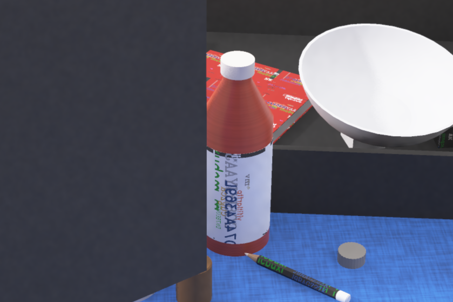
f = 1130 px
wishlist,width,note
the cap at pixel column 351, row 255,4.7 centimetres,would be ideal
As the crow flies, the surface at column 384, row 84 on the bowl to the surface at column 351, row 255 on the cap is 26.2 centimetres.
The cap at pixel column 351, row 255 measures 2.6 centimetres across.
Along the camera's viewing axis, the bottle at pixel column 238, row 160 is 101.4 centimetres out.
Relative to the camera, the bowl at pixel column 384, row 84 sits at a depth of 124.9 centimetres.
